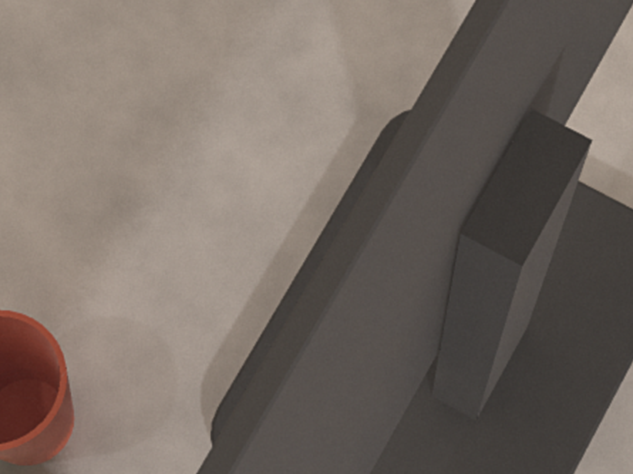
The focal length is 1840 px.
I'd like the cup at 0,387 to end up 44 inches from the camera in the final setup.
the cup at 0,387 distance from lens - 36 inches
